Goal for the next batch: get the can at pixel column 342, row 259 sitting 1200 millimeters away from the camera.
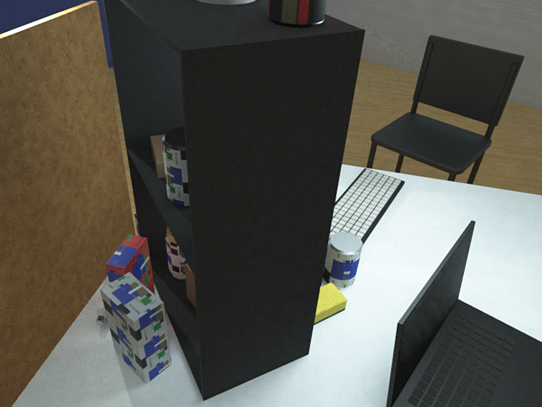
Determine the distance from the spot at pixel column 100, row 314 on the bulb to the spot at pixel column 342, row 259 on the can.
about 508 millimeters
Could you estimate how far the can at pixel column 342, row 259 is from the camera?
about 937 millimeters
